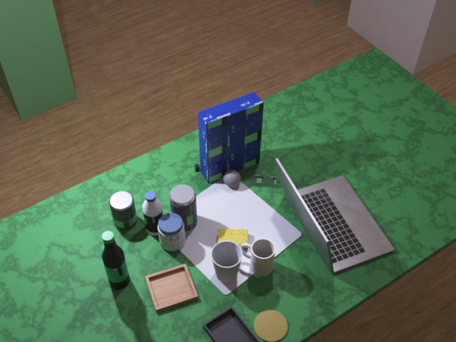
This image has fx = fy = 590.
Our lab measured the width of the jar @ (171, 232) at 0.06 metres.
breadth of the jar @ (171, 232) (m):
0.06
